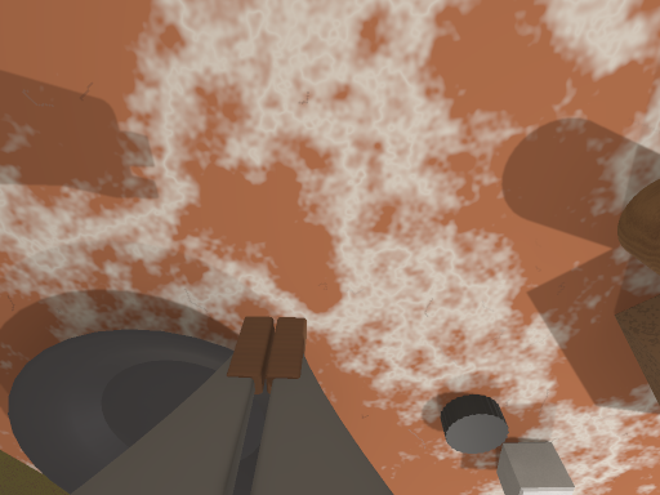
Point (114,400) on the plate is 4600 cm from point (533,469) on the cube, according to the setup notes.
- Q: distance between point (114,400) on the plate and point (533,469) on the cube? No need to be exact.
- I think there's been a mix-up: it looks like 23 cm, not 4600 cm.
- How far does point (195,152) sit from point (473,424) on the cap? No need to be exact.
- 19 cm
